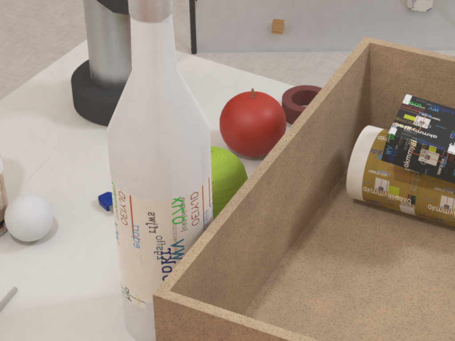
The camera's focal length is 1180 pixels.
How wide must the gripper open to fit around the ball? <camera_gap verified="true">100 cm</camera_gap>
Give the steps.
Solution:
Depth = 100.0 cm (from the question)
Opposite edges: (4, 217), (53, 217)
Size in pixels = 53 - 4 = 49 px
Actual size = depth * size in pixels / focal length = 100.0 * 49 / 1180 = 4.2 cm
